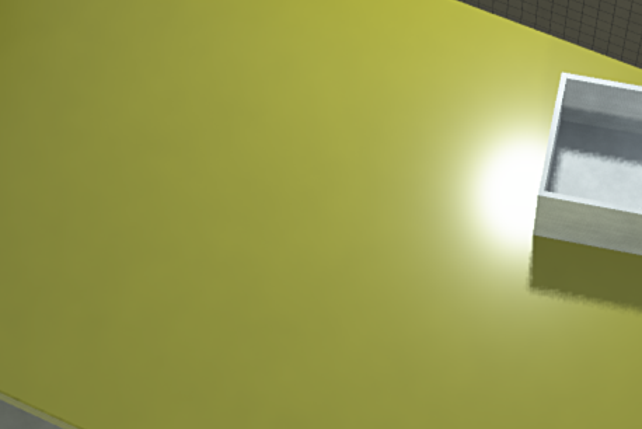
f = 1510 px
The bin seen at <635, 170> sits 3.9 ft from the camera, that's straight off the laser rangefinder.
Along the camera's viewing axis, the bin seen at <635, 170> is 3.9 ft out.
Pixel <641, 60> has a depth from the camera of 5 ft.
